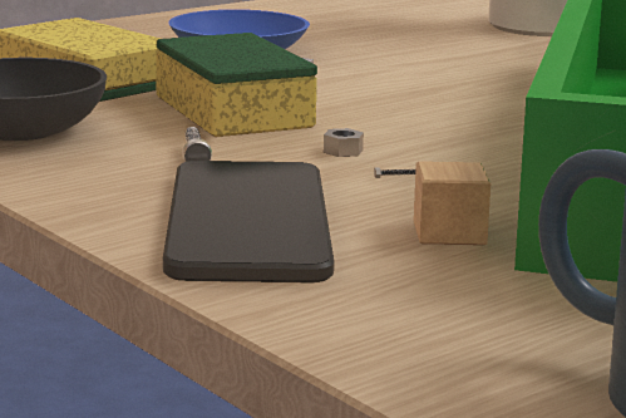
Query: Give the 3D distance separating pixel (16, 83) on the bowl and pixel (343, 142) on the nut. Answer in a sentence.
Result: Taking depth into account, pixel (16, 83) on the bowl and pixel (343, 142) on the nut are 20.4 cm apart.
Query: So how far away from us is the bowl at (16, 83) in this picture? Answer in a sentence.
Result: The distance from the camera to the bowl at (16, 83) is 84.3 cm.
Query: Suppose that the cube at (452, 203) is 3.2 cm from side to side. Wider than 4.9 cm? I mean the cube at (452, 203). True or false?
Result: False
